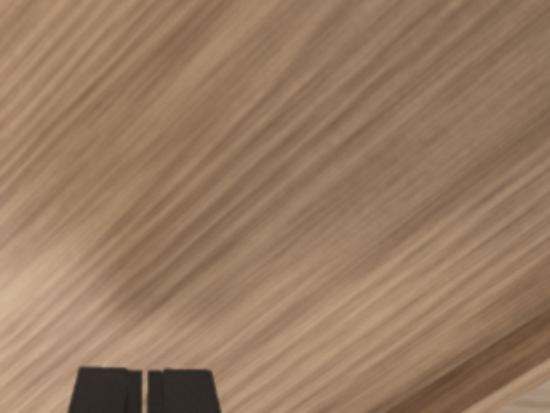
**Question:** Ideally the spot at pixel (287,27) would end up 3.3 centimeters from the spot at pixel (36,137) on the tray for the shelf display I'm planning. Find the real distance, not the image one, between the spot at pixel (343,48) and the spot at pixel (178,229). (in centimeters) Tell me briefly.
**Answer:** Roughly 3.9 cm in a straight line.

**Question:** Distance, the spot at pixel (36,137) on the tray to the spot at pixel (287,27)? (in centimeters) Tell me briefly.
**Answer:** Around 4.1 cm.

